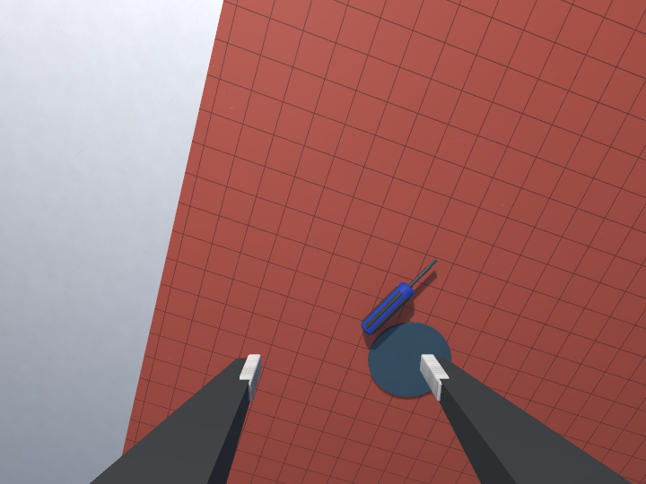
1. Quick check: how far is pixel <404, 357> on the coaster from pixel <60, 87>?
Approx. 136.8 cm
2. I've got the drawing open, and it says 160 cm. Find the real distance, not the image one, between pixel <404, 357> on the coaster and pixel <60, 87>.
160 cm
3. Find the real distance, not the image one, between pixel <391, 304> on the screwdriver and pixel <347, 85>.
Approx. 26.8 cm
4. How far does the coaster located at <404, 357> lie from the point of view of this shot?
Approx. 35.7 cm
